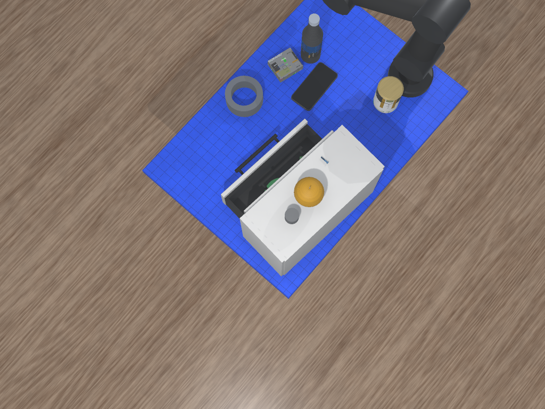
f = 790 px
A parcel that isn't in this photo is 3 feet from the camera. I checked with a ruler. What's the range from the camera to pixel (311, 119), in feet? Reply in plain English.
8 feet or so.
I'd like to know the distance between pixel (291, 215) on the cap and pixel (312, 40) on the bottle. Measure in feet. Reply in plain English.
I get 2 feet.
